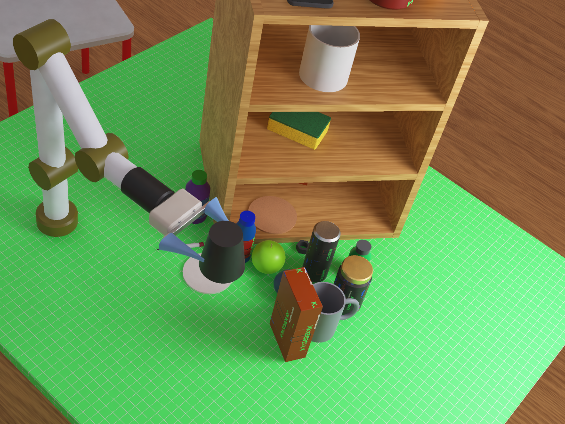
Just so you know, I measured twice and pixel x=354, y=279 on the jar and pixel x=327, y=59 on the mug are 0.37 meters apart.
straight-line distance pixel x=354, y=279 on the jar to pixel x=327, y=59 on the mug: 0.37 meters
